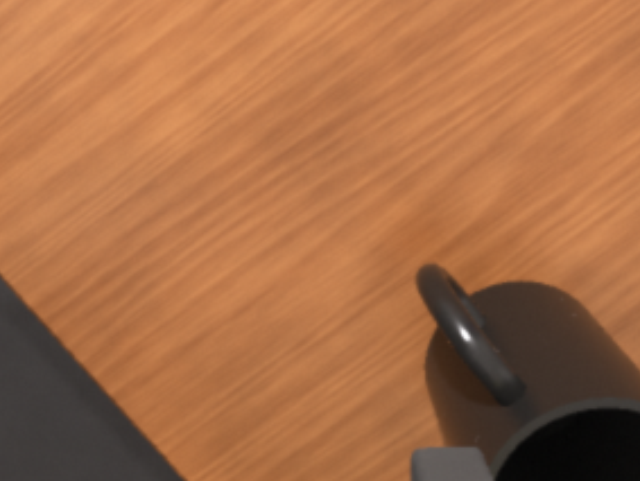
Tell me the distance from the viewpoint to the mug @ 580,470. About 34.7 centimeters
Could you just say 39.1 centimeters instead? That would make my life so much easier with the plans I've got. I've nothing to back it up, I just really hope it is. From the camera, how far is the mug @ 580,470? About 34.7 centimeters
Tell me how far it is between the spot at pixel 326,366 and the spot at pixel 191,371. About 5.2 centimeters
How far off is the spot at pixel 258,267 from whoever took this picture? About 35.2 centimeters
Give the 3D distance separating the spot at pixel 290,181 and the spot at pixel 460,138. About 6.2 centimeters
